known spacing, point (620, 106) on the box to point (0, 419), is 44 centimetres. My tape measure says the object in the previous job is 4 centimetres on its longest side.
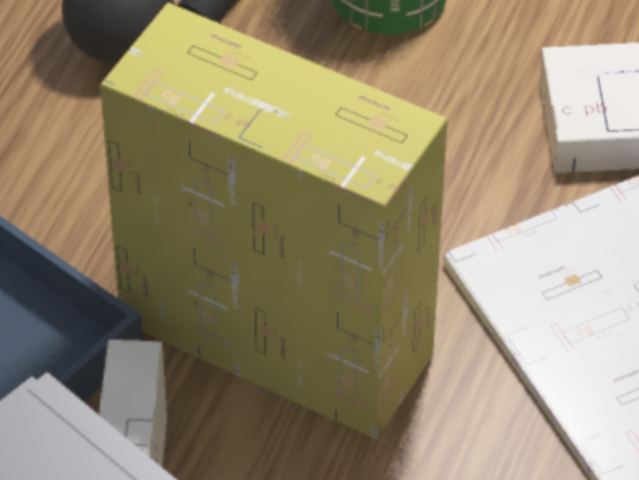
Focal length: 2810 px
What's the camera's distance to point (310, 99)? It's 119 centimetres away.
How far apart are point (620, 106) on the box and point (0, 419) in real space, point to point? It comes to 44 centimetres.
